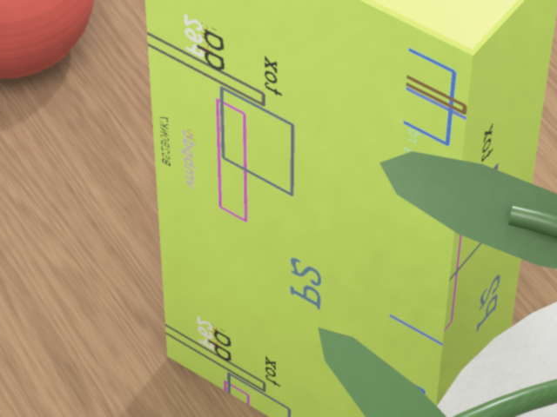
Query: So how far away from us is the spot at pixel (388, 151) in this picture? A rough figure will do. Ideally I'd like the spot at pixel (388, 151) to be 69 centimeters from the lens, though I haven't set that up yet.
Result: About 48 centimeters.
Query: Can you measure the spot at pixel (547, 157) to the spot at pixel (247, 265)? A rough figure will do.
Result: About 15 centimeters.
